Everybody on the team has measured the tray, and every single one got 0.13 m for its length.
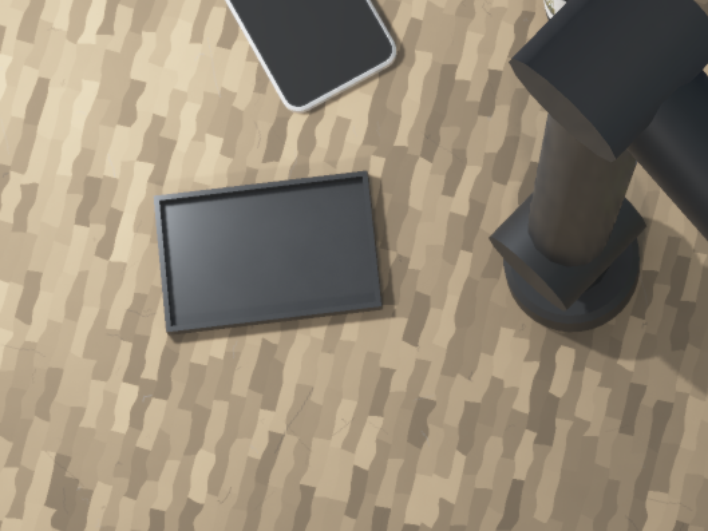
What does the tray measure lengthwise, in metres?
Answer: 0.13 m
